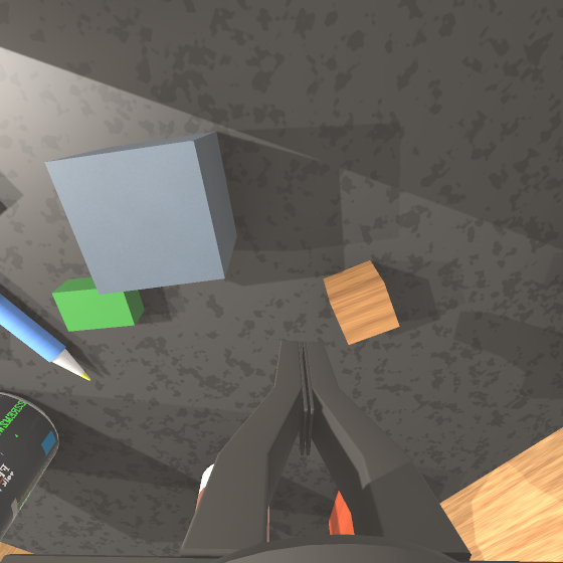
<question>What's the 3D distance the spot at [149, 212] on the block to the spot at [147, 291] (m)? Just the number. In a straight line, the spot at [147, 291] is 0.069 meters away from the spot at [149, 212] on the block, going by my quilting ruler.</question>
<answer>0.069</answer>
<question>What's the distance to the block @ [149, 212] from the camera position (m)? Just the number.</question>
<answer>0.106</answer>
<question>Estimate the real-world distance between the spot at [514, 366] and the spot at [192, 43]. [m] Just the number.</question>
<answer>0.214</answer>
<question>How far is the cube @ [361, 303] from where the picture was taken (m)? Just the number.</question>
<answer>0.145</answer>
